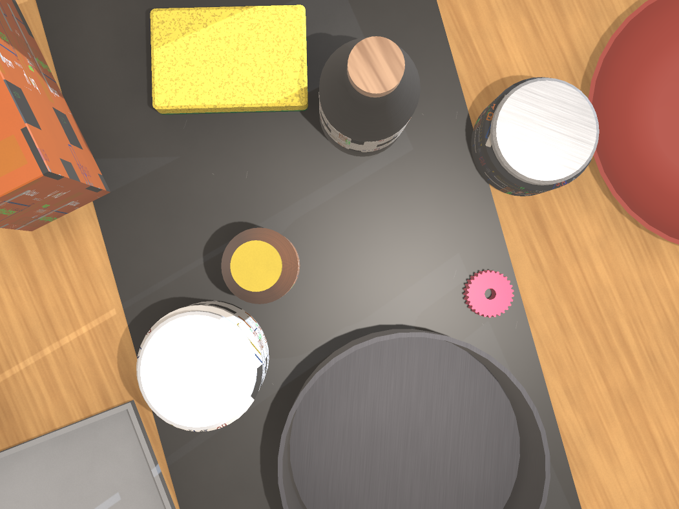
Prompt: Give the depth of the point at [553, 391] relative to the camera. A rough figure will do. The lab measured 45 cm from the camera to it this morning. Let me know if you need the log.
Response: 45 cm.

